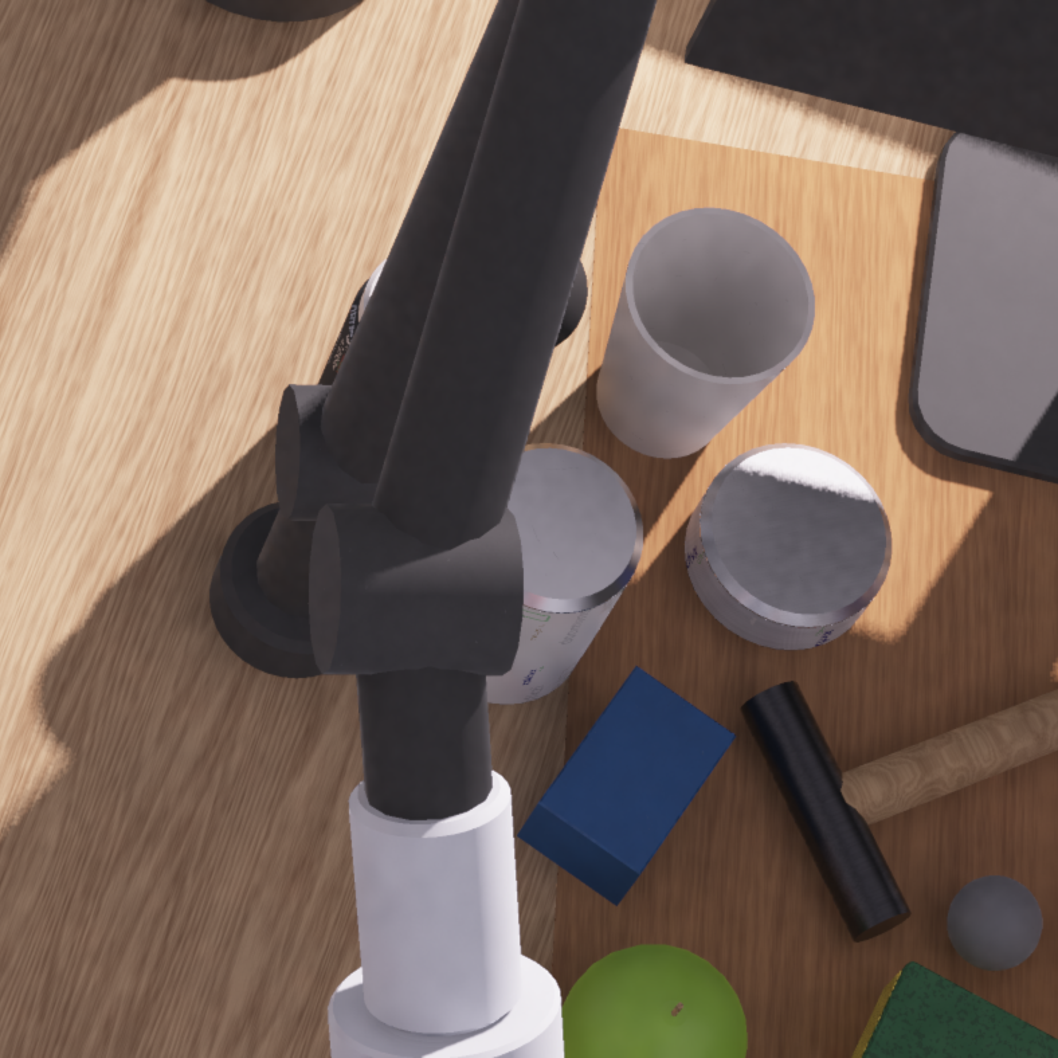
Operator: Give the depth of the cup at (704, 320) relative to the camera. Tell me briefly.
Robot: Measured from the camera, the cup at (704, 320) is 1.99 metres away.
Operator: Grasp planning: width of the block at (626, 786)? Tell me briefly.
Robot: Edge to edge, the block at (626, 786) spans 0.05 metres.
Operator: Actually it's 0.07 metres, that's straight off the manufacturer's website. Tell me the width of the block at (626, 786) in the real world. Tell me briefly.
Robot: In reality, the block at (626, 786) is 0.07 metres wide.
